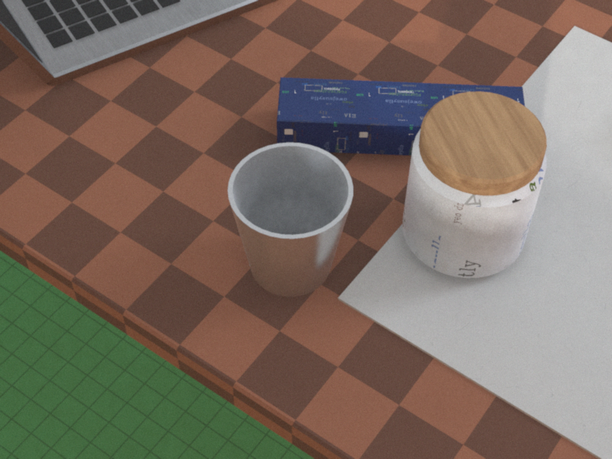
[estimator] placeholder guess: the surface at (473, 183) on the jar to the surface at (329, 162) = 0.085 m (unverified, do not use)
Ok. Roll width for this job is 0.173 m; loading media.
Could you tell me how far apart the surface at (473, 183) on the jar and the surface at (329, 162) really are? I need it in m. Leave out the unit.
0.096

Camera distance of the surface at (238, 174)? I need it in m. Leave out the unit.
0.653

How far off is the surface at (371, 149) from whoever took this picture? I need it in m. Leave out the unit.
0.76

